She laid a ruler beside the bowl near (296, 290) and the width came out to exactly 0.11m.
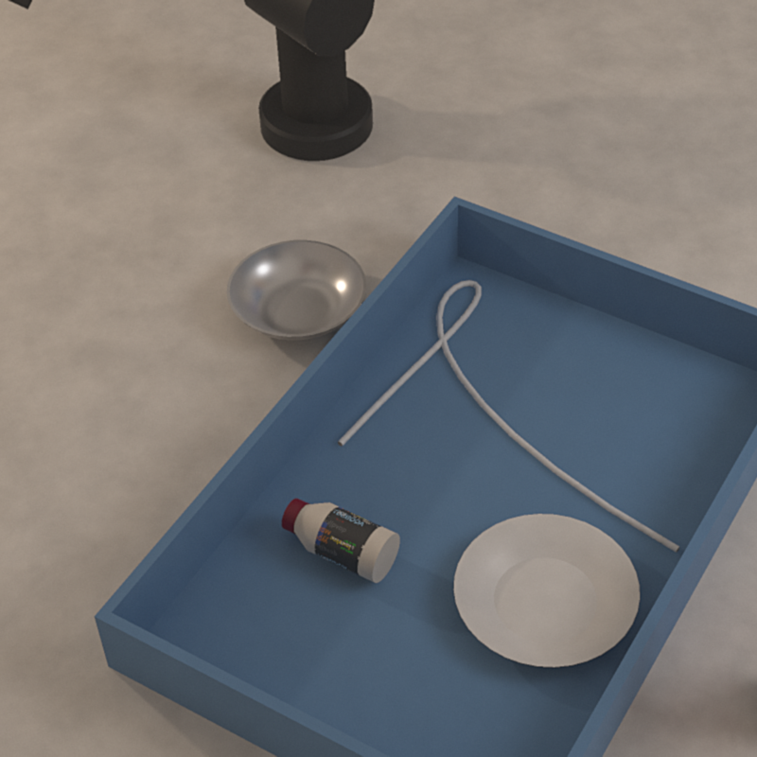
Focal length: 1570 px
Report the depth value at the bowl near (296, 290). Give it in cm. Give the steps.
Physical size = 11.0 cm (as stated)
Edges: (227, 290), (365, 290)
Size in pixels = 365 − 227 = 138 px
Distance from the camera = focal length × physical size ÷ size in pixels = 1570 × 11.0 ÷ 138 = 125.1 cm
